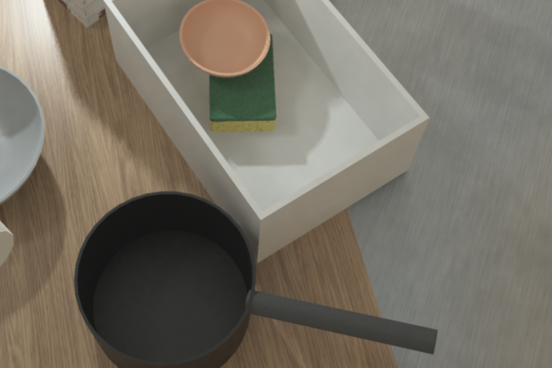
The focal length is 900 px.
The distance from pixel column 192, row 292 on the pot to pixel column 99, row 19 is 363 millimeters.
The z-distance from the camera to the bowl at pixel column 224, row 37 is 1014 millimeters.
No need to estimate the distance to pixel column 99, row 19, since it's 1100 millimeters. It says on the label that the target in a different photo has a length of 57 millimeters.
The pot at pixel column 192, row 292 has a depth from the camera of 956 millimeters.
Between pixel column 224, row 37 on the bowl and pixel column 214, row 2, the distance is 42 millimeters.
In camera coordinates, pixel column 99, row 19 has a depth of 1100 millimeters.
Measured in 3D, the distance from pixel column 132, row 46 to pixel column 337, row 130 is 258 millimeters.
